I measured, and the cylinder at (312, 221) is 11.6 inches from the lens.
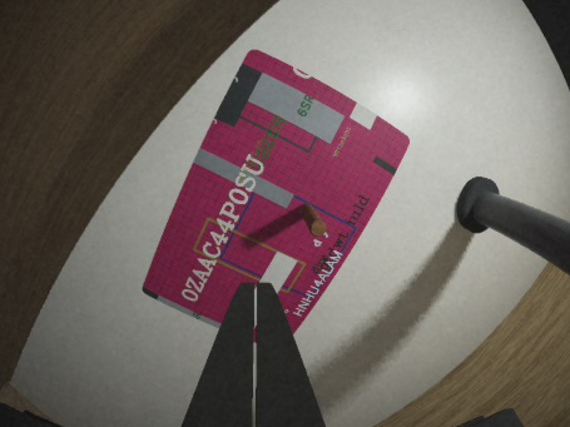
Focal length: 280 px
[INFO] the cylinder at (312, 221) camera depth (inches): 11.6
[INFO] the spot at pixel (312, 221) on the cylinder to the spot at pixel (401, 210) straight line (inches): 6.5
